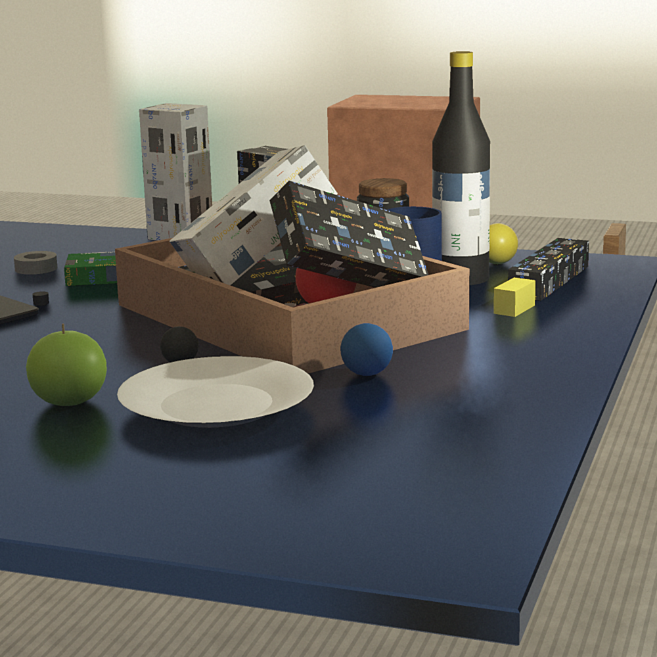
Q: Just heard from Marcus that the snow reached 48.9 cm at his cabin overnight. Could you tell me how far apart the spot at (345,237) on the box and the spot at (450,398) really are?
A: About 25.5 cm apart.
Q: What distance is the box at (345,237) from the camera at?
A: Somewhere near 157.8 cm.
